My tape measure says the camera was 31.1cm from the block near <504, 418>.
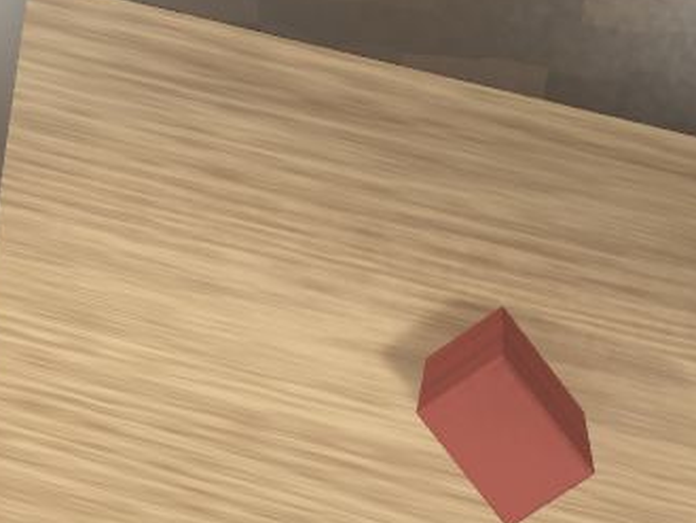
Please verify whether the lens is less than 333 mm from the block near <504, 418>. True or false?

true

